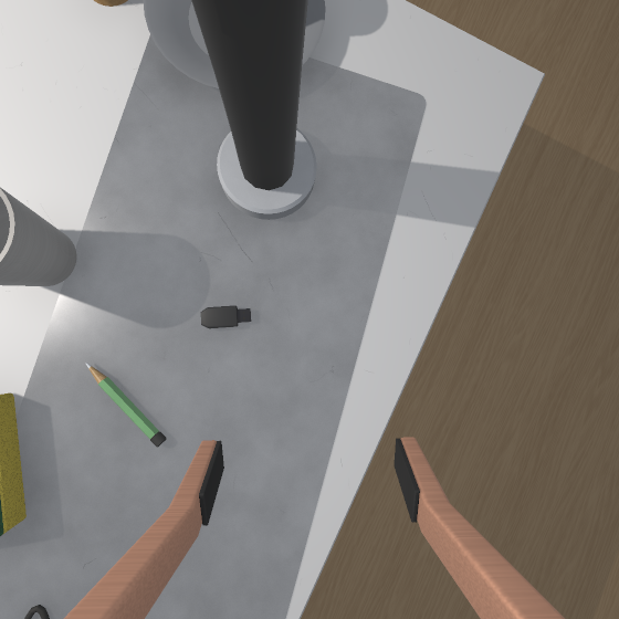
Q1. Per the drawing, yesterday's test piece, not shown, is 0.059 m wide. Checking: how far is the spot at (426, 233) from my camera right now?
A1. Roughly 0.37 m

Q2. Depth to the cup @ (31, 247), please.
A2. Roughly 0.27 m

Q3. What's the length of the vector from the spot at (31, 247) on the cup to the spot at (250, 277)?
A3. Roughly 0.17 m

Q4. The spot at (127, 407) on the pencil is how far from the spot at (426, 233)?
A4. Roughly 0.32 m

